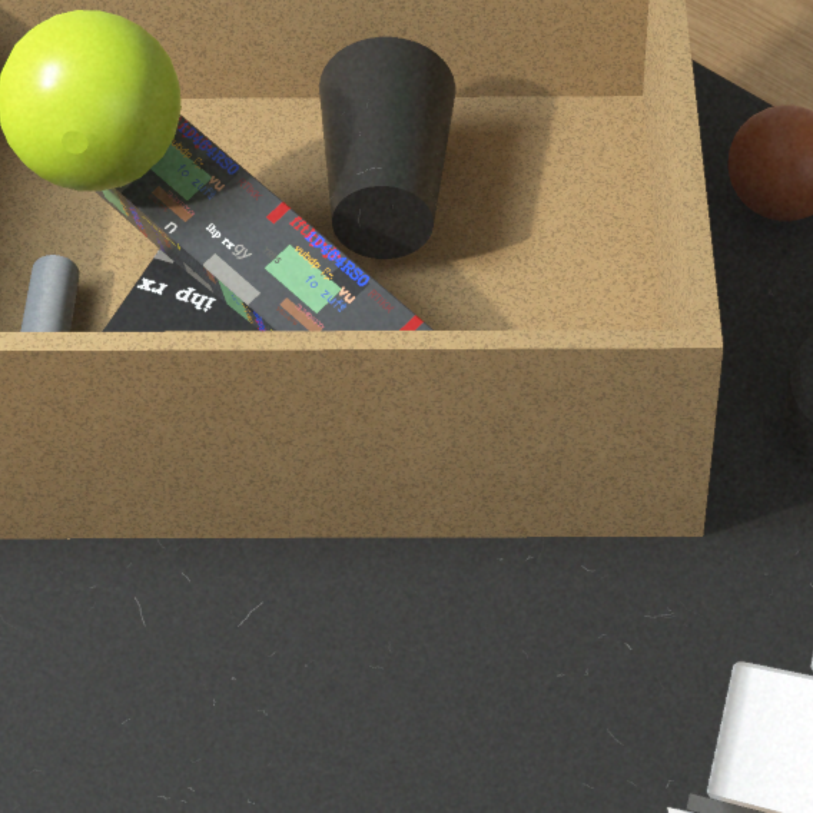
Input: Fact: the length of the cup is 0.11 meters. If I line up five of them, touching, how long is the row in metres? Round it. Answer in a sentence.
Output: That comes to 0.55 meters.
